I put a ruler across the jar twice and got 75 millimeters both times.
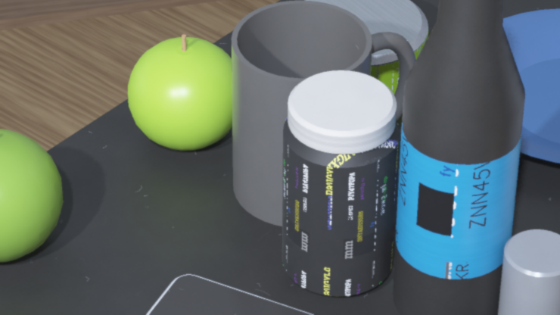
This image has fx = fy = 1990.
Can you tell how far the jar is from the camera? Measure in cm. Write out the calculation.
Real size ≈ 7.5 cm (as stated)
Endpoints: (282, 182), (396, 184)
Size in pixels = √((396 - 282)² + (184 - 182)²) = 114 px
Distance = focal length × real size / size in pixels = 1990 × 7.5 / 114 = 130.9 cm
